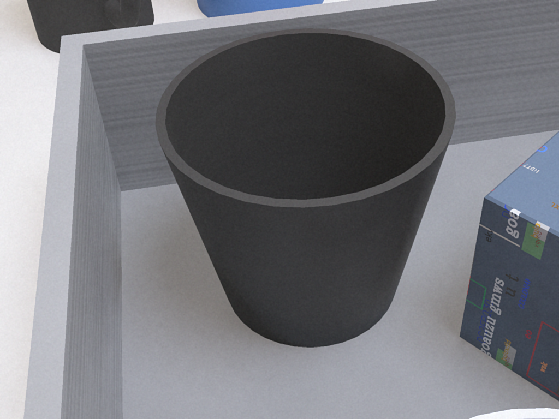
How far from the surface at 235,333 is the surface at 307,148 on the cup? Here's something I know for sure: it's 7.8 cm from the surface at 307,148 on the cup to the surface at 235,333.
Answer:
You said it's 7.8 cm.
